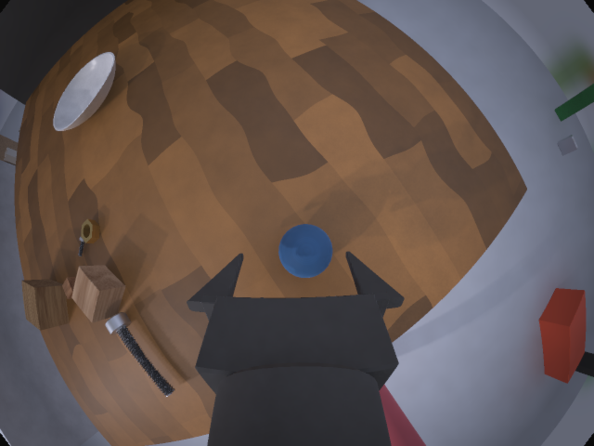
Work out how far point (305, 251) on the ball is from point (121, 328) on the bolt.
Somewhere around 214 millimetres.
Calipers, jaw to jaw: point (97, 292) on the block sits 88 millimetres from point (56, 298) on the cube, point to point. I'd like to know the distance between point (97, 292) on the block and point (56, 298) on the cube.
88 millimetres
